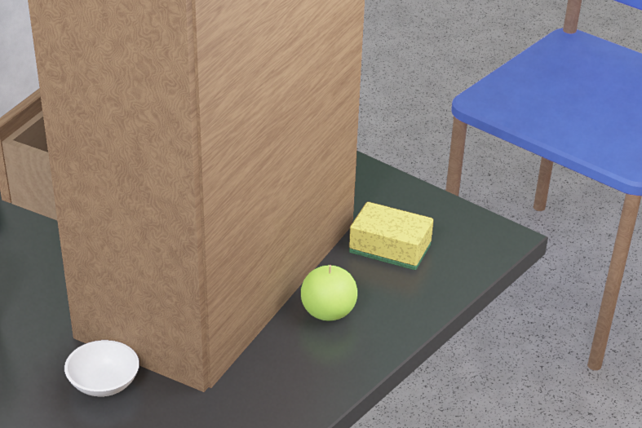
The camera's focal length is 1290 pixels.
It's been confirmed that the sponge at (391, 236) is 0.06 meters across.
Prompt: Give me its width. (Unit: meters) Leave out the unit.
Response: 0.06

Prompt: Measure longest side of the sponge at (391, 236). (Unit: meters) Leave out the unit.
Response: 0.09

